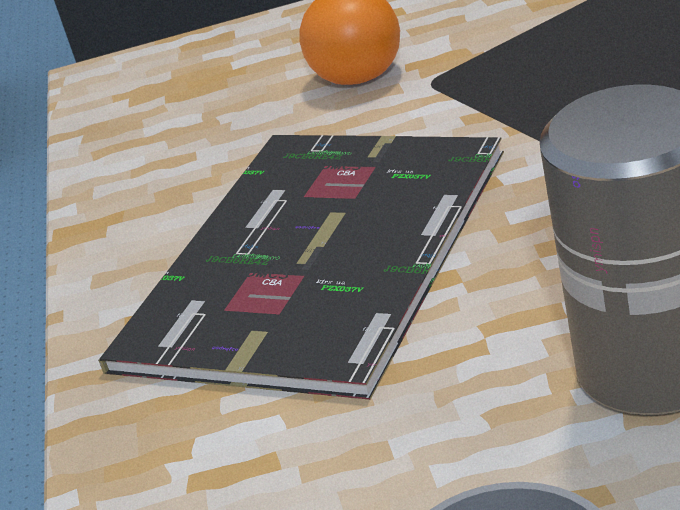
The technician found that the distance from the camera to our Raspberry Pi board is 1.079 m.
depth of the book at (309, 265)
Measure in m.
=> 0.714 m
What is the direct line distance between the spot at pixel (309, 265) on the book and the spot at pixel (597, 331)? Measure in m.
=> 0.189 m
